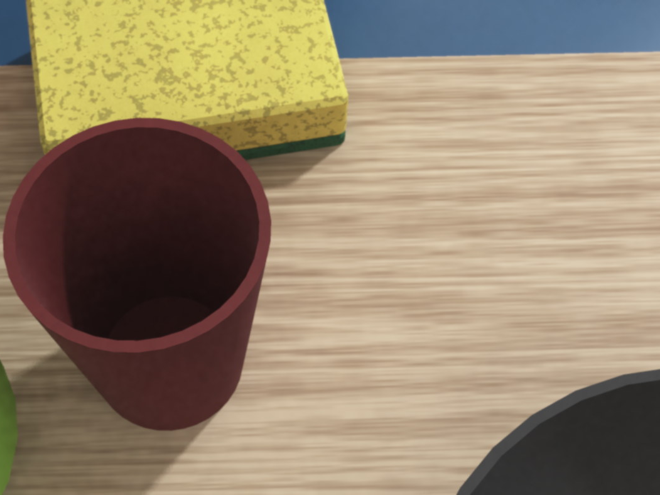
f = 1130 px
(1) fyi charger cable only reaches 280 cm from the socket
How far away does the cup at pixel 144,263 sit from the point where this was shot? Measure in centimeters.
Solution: 34.5
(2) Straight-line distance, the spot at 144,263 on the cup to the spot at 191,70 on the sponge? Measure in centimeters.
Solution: 7.2
